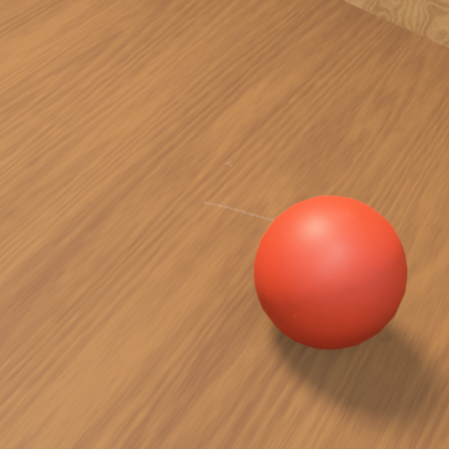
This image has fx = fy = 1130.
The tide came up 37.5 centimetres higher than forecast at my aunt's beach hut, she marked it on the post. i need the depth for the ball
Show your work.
Actual span ≈ 4.2 cm
Edges: (276, 218), (384, 326)
Span in pixels = √((384 − 276)² + (326 − 218)²) = 153 px
Depth = focal length × actual span ÷ span in pixels = 1130 × 4.2 ÷ 153 = 31.0 cm
